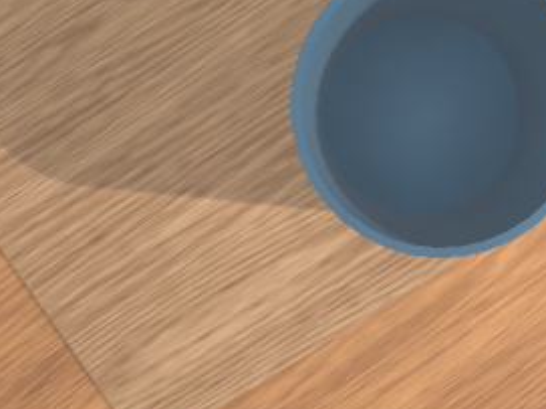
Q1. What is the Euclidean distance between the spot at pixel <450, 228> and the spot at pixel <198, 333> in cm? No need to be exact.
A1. 13

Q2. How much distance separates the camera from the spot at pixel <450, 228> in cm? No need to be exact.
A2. 25

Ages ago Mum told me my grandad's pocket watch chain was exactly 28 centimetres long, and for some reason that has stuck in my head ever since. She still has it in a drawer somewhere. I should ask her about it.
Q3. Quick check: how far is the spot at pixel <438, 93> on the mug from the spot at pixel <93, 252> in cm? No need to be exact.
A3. 16

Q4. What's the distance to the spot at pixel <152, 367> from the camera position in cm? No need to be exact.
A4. 33

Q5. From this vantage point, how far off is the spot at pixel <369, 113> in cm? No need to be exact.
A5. 30

